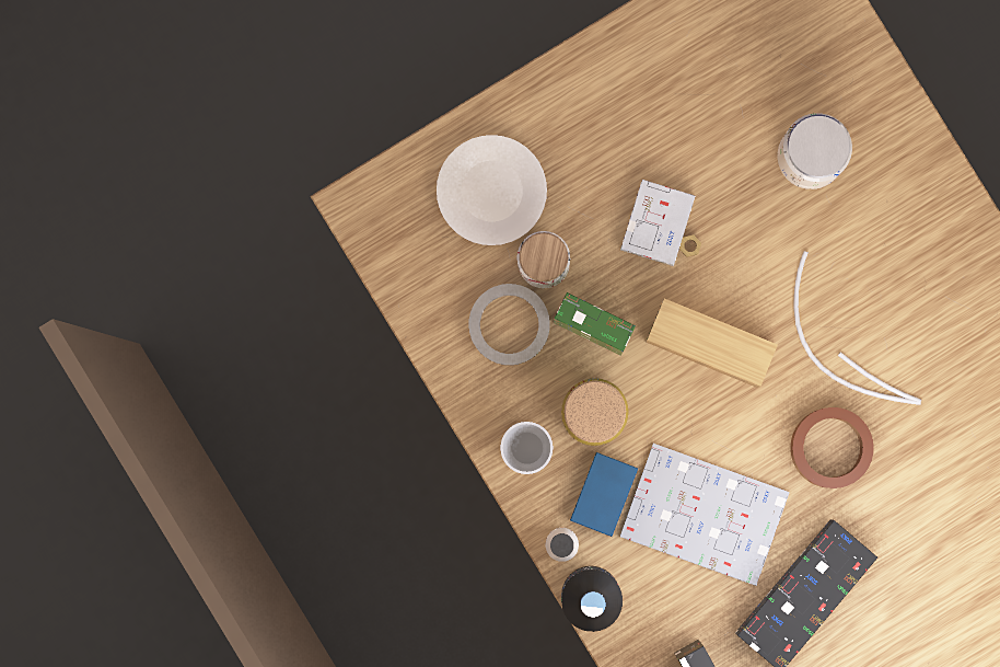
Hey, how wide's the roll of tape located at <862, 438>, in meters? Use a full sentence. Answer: The span of the roll of tape located at <862, 438> from edge to edge is 0.1 m.
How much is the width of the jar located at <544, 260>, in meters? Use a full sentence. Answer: The width of the jar located at <544, 260> is 0.06 m.
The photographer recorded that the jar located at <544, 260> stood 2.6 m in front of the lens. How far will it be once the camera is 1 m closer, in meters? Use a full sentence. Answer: Going by the figure you gave, it's 1.6 m.
